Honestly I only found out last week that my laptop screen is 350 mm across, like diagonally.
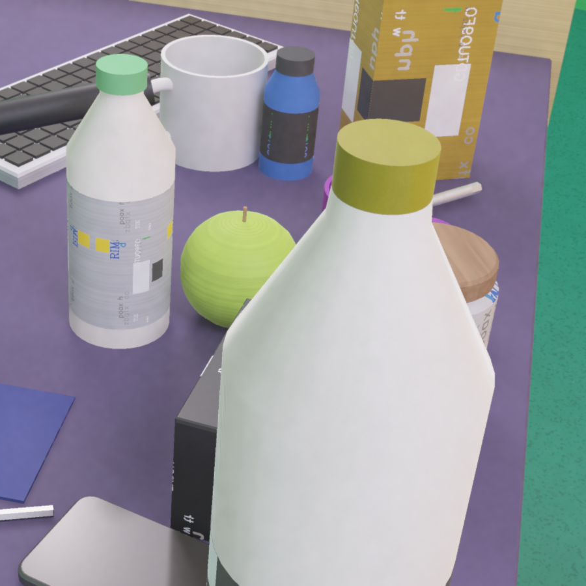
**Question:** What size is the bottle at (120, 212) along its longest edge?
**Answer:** Roughly 188 mm.

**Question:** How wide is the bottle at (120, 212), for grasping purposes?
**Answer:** Roughly 65 mm.

